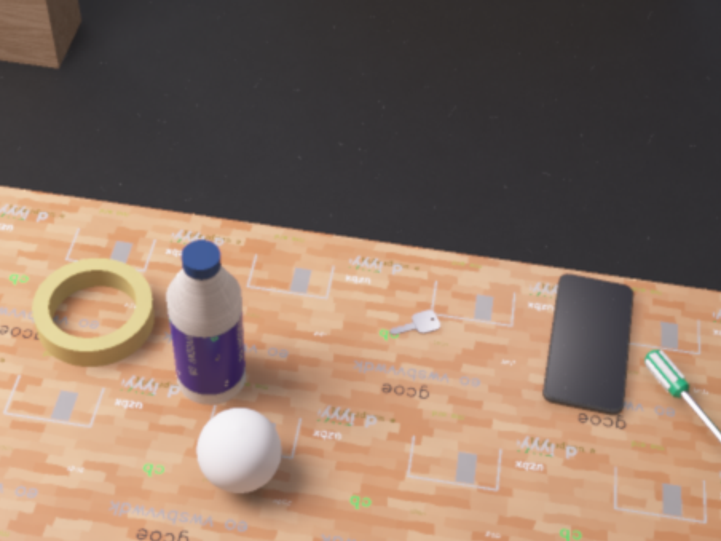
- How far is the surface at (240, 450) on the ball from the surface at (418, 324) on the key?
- 233 mm
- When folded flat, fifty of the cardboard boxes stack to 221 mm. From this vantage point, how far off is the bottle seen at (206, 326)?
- 929 mm
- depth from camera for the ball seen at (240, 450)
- 916 mm
